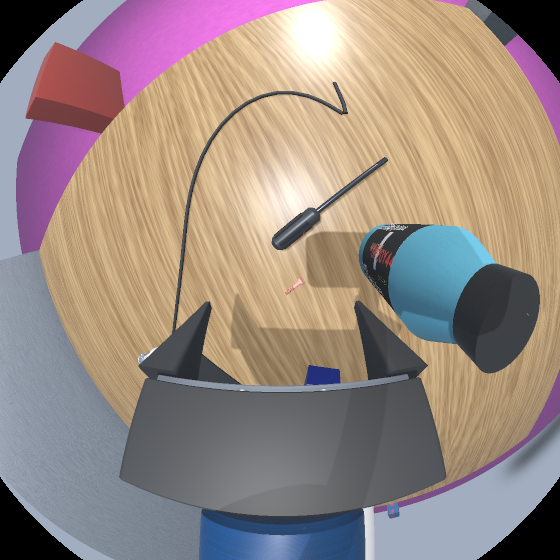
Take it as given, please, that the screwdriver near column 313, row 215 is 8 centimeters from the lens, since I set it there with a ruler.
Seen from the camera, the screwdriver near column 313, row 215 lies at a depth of 8 centimeters.
